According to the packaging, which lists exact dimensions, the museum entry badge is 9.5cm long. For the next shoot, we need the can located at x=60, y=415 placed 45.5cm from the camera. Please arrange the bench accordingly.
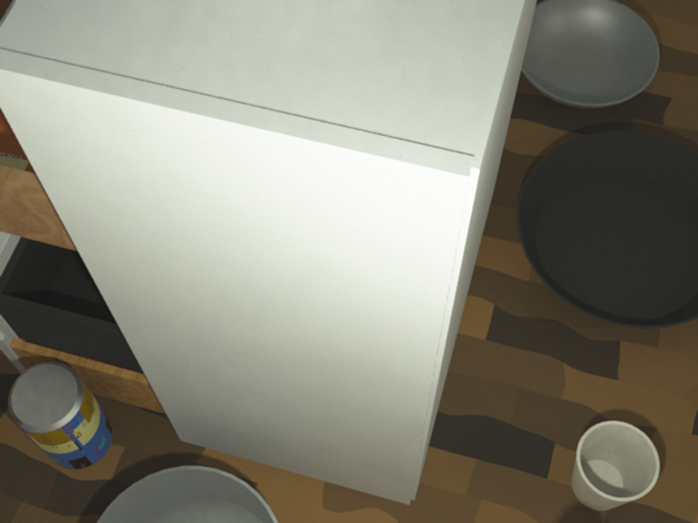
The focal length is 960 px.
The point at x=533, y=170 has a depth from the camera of 103.8cm.
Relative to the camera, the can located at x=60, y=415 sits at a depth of 83.1cm.
